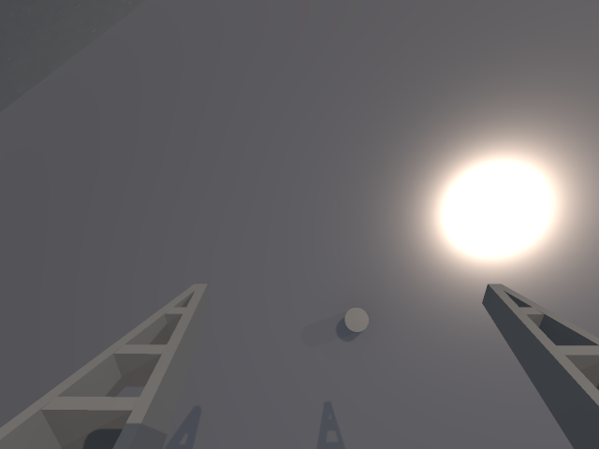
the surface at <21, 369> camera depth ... 14.6 in.
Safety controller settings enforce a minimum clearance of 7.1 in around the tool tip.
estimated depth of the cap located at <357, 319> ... 11.4 in.
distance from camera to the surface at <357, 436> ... 11.3 in.
